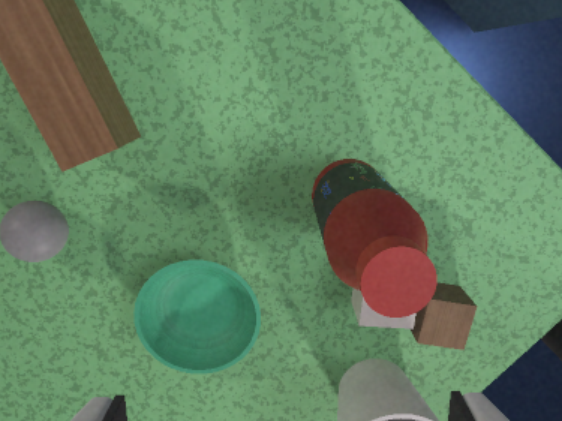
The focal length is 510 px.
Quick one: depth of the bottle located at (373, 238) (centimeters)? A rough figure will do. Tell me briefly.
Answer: Close to 21 centimetres.
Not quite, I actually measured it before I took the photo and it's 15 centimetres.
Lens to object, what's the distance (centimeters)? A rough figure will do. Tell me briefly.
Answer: It's 15 centimetres.
